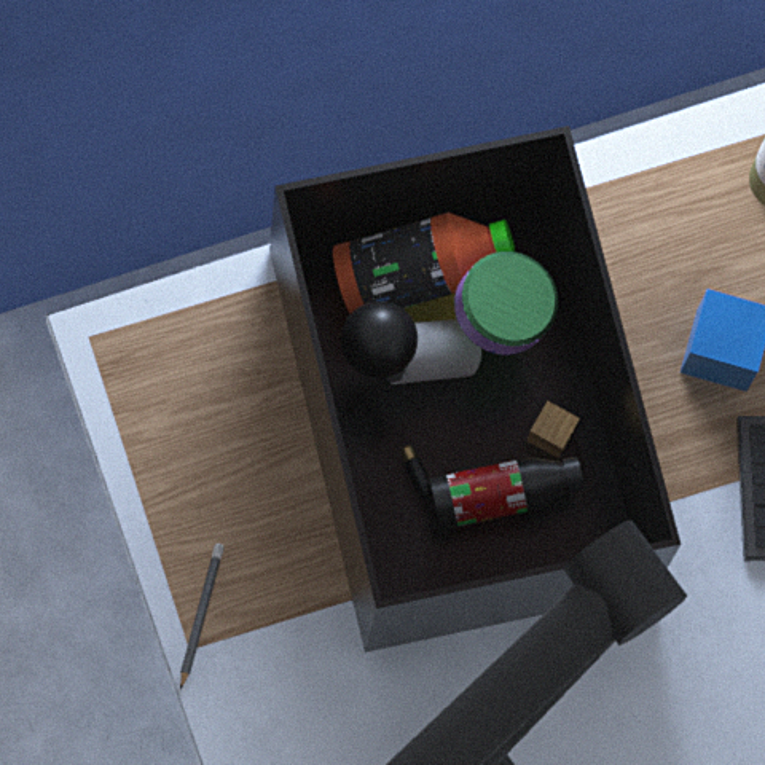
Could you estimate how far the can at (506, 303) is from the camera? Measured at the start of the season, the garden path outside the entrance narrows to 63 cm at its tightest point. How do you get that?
True size ≈ 9.0 cm
Opposite edges: (469, 339), (541, 266)
Size in the image = √((541 − 469)² + (339 − 266)²) = 103 px
Focal length ≈ 3380 px
Depth = focal length × true size ÷ size in the image = 3380 × 9.0 ÷ 103 = 295.3 cm
